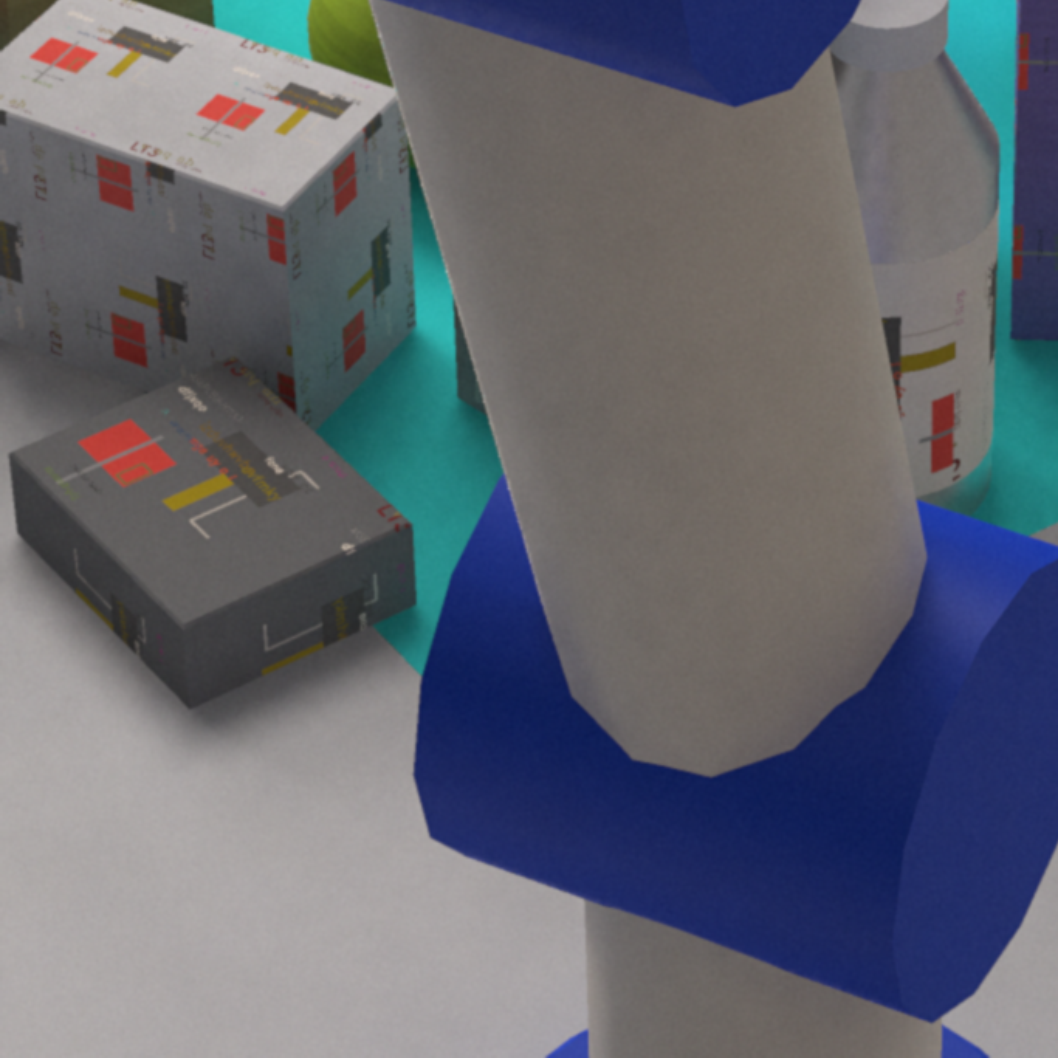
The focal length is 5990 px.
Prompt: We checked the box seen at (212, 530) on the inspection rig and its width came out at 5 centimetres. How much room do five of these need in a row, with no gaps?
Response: It works out to 25 centimetres.

